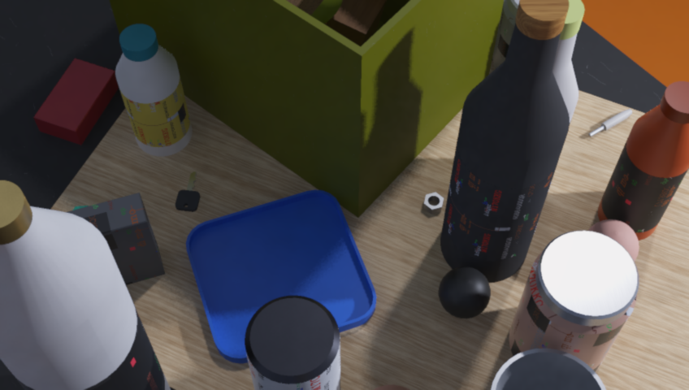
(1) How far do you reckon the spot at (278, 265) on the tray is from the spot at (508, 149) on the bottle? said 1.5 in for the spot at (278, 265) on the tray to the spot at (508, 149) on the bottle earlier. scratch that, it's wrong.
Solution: Around 10 in.
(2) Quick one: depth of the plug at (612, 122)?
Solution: Around 35.2 in.
